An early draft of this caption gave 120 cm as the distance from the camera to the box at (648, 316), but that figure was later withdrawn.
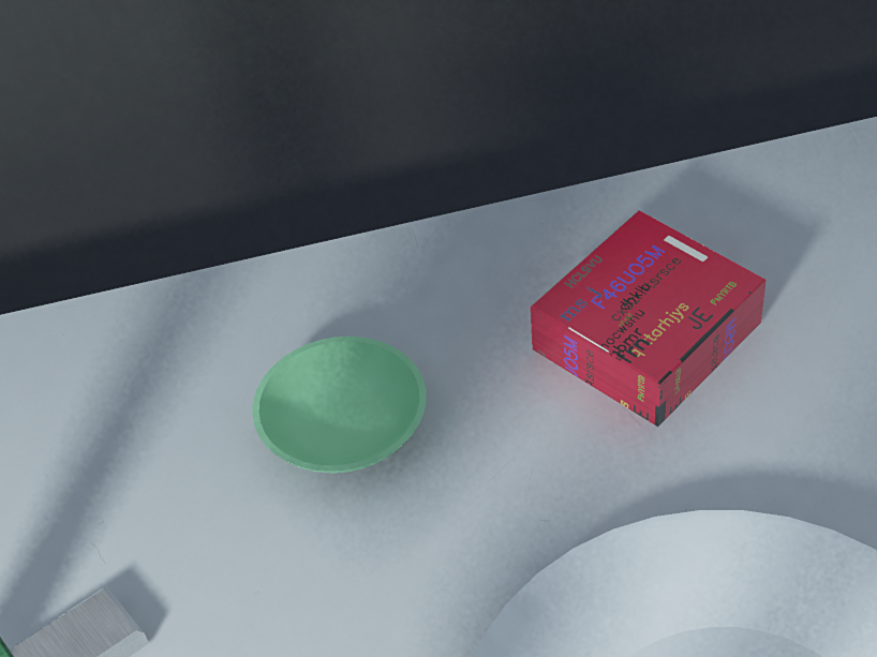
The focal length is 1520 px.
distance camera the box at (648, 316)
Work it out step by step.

True size ≈ 8.1 cm
Opposite edges: (574, 268), (722, 360)
Size in the image = √((722 - 574)² + (360 - 268)²) = 174 px
Distance from the camera = focal length × true size / size in the image = 1520 × 8.1 / 174 = 70.8 cm
